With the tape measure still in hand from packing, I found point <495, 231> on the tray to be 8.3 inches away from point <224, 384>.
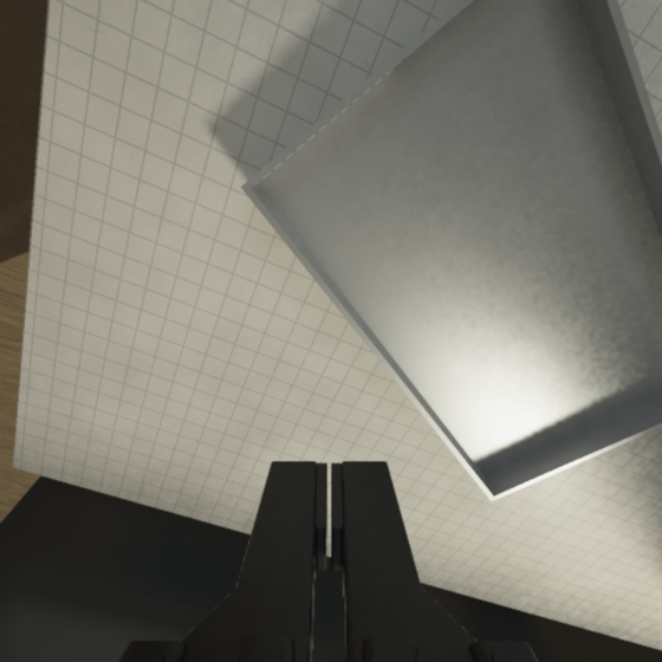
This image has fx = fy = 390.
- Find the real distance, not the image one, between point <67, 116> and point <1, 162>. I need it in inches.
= 16.8
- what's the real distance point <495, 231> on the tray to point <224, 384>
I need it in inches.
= 8.3
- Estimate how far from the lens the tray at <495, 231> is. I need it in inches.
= 9.1
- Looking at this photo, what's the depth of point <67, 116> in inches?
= 8.3
